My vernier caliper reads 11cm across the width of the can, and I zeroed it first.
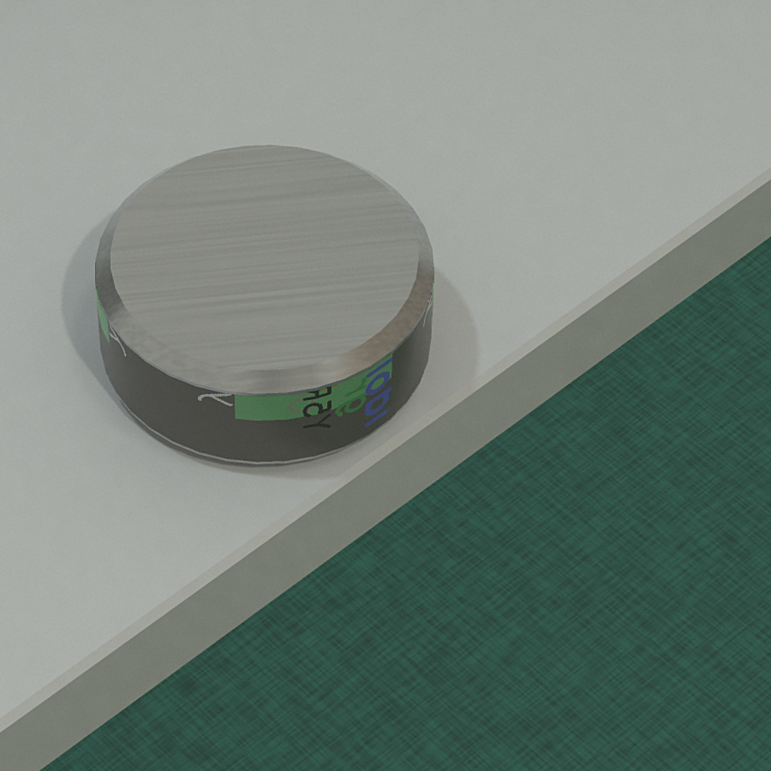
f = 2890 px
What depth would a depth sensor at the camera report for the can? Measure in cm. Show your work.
Actual size ≈ 11.0 cm, as given
Opposite edges: (97, 304), (432, 304)
Apparent size = 432 − 97 = 335 px
Depth = focal length × actual size / apparent size = 2890 × 11.0 / 335 = 94.9 cm
